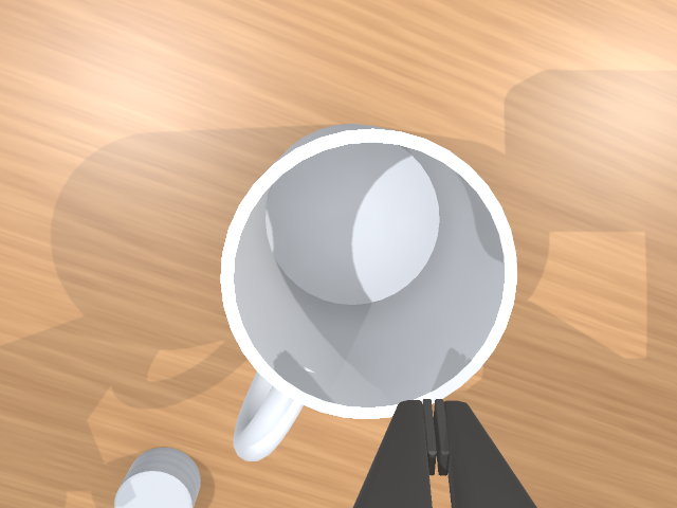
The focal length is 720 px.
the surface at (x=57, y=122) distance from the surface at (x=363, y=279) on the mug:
122 millimetres
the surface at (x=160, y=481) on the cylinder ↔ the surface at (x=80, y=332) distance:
62 millimetres
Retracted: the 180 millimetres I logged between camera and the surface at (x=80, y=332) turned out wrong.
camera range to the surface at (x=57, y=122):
258 millimetres
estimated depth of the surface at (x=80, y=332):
273 millimetres
